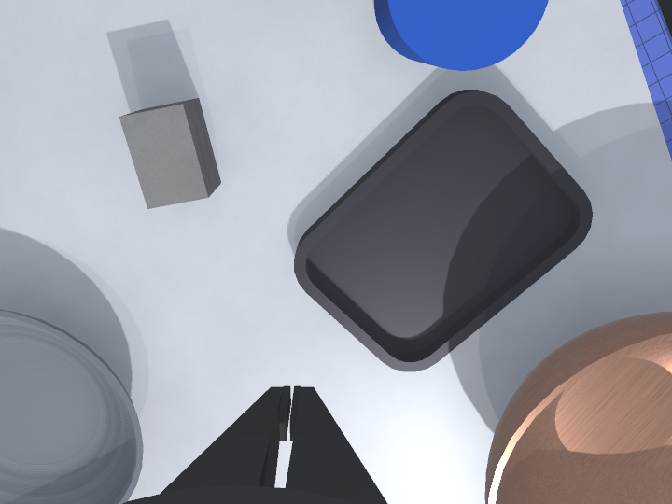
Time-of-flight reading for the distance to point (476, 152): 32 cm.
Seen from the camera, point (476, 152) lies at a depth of 32 cm.
